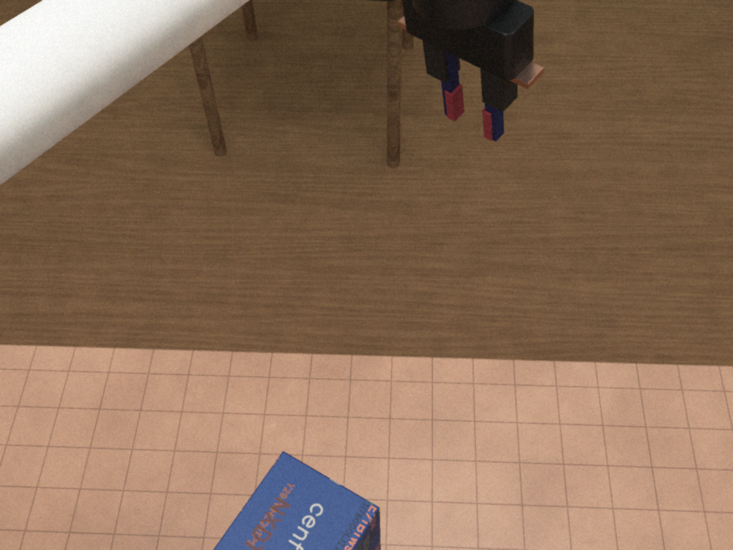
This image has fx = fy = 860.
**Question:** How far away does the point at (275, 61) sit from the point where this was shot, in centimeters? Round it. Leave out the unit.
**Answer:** 205

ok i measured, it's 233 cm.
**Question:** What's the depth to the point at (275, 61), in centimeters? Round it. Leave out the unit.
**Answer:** 233

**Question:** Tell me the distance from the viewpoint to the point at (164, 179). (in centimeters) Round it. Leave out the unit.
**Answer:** 210

